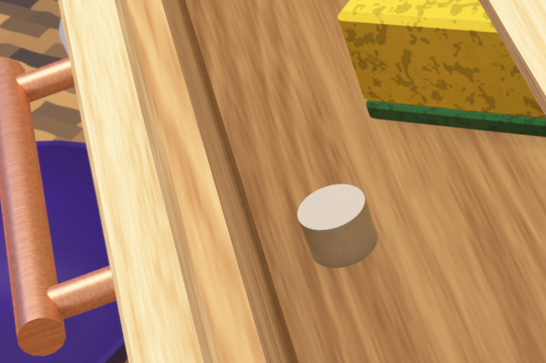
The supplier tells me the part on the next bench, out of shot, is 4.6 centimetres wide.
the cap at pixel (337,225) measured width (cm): 1.9
